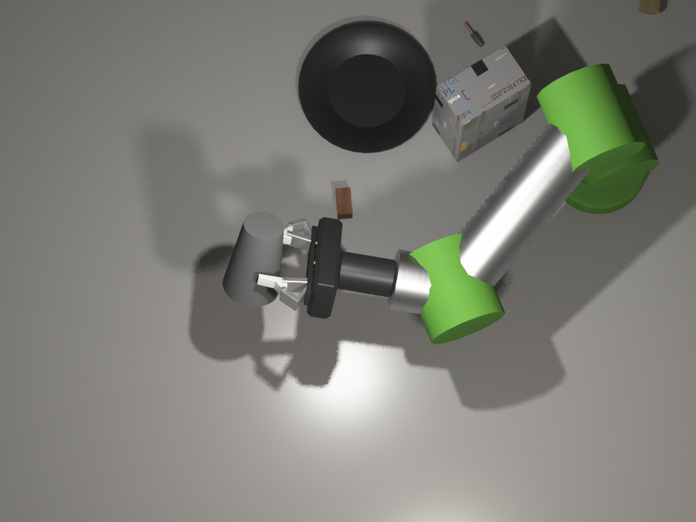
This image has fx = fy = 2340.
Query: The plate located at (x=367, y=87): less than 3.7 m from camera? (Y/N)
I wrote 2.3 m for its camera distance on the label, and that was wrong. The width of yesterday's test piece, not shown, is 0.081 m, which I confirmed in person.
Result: Y
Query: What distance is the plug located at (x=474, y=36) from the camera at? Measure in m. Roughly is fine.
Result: 3 m
